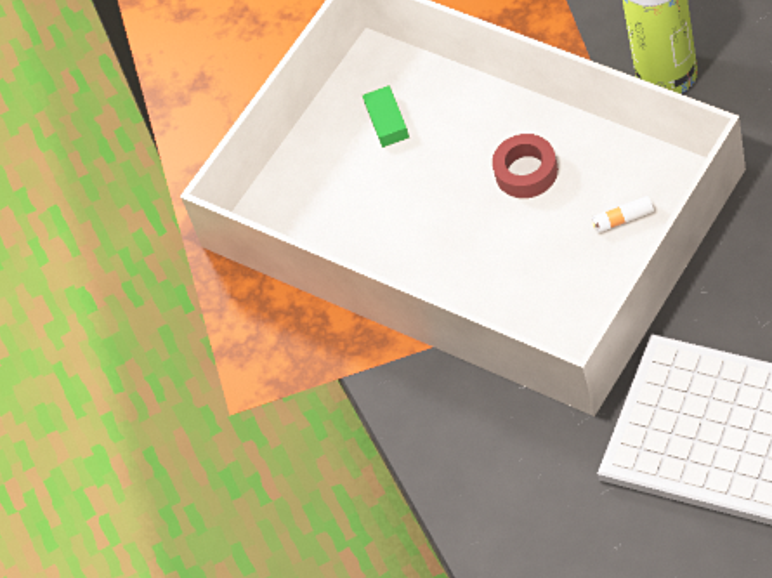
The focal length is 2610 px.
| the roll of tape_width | 0.05 m |
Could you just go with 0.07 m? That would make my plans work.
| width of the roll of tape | 0.05 m |
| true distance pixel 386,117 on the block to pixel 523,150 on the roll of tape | 0.13 m |
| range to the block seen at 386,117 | 2.23 m |
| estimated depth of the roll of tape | 2.2 m |
